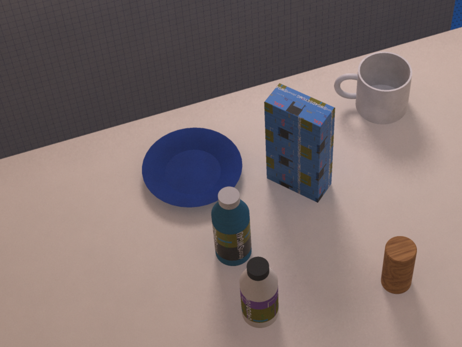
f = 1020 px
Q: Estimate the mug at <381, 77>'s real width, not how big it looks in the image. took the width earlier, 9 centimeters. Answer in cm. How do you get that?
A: Actual size = 9.0 cm (given)
No estimate is needed, so the answer is 9.0 cm.
